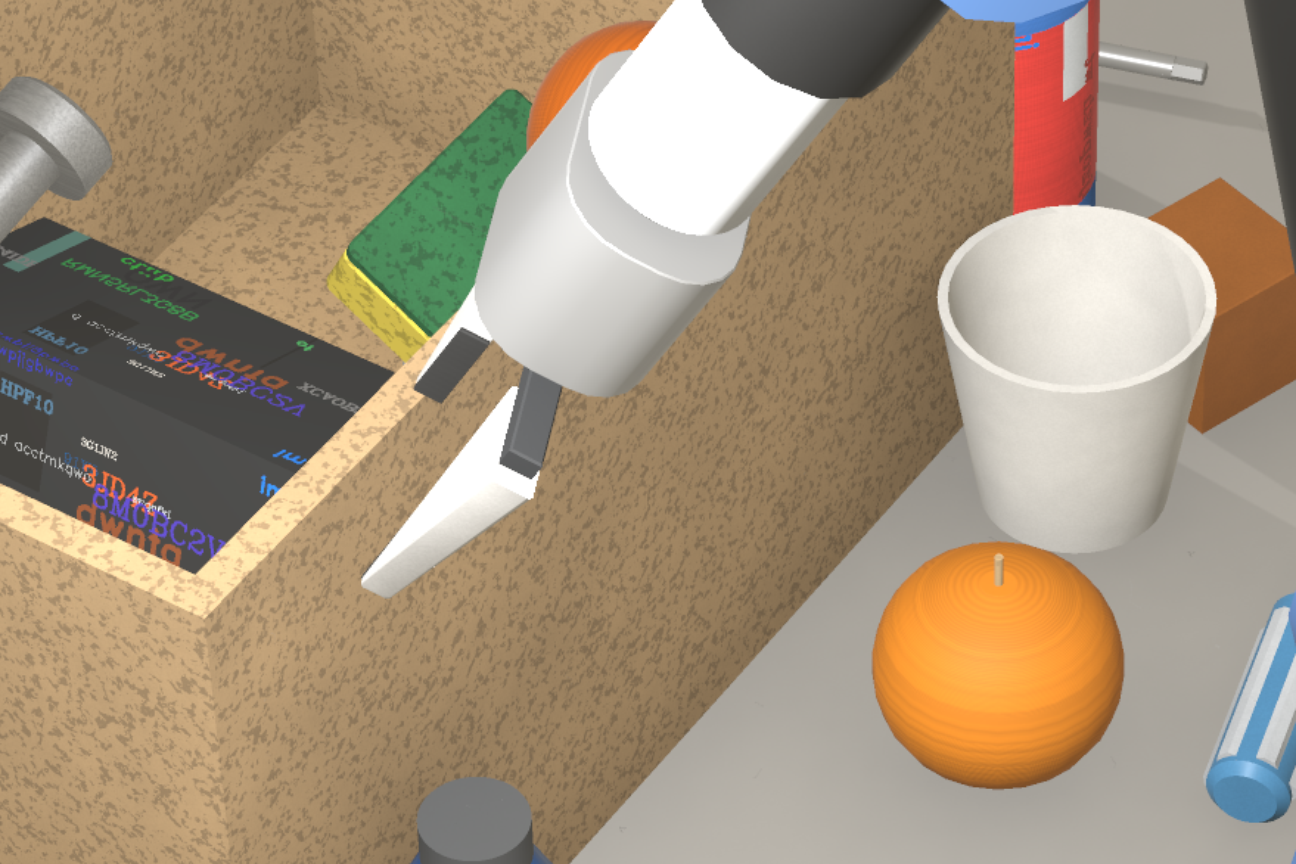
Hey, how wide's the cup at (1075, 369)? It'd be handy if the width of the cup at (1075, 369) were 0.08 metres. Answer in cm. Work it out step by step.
Depth ≈ 184.5 cm
Endpoints: (947, 345), (1190, 408)
Apparent size = sqrt((1190 - 947)^2 + (408 - 345)^2) = 251 px
Focal length ≈ 6450 px
Actual size = depth * apparent size / focal length = 184.5 * 251 / 6450 = 7.2 cm
